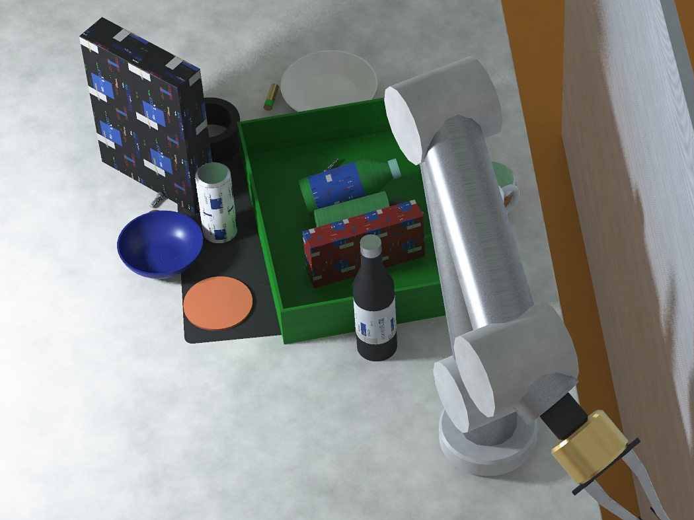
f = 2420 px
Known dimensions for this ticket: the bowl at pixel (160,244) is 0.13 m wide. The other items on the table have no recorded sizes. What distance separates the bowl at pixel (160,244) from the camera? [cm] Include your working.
Real size ≈ 13.0 cm, as given
Edges: (117, 244), (201, 244)
Size in the image = 201 - 117 = 84 px
Distance from the camera = focal length × real size / size in the image = 2420 × 13.0 / 84 = 374.5 cm
